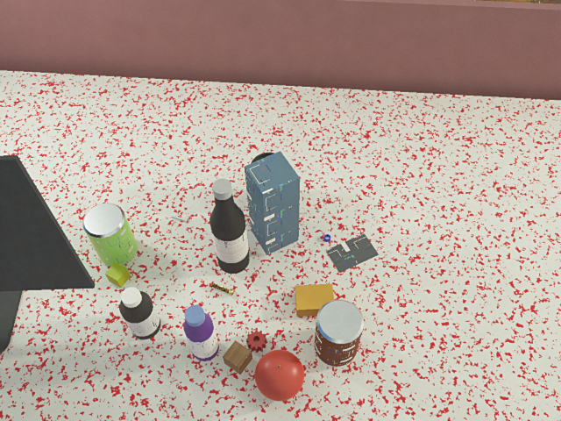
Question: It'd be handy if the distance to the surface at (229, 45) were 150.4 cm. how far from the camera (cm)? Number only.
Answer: 129.8

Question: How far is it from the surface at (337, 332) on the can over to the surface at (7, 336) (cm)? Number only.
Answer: 57.2

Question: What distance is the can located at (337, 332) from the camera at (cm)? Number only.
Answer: 88.2

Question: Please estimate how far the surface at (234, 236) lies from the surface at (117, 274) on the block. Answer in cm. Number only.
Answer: 23.9

